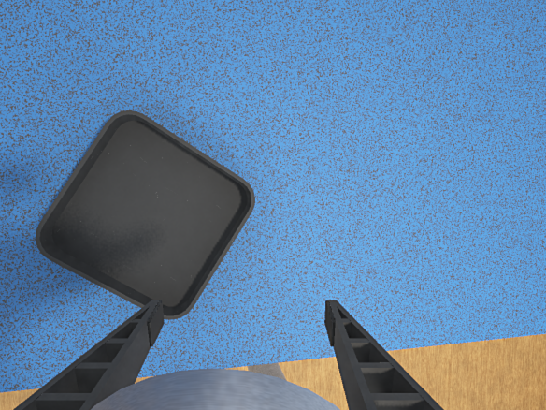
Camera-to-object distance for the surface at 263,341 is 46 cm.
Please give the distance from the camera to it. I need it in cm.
46 cm
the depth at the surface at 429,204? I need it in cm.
roughly 50.7 cm
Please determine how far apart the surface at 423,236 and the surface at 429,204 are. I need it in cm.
roughly 4.6 cm
